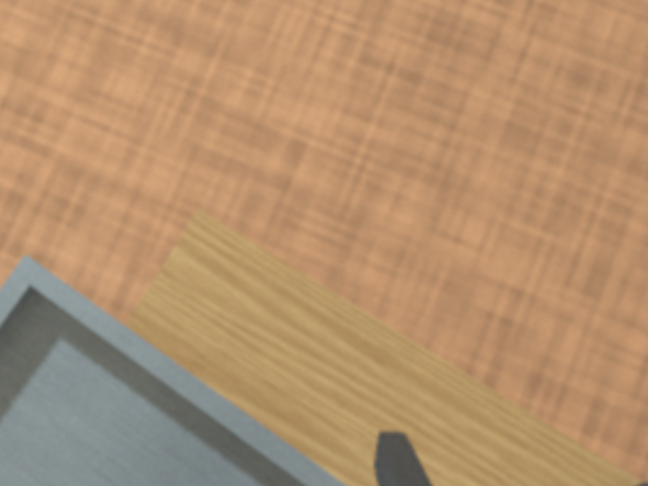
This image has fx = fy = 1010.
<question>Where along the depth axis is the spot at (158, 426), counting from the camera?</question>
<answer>0.341 m</answer>
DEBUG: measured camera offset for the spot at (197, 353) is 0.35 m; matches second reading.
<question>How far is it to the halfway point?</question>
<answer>0.175 m</answer>
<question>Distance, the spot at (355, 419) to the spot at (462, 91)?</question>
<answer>0.123 m</answer>
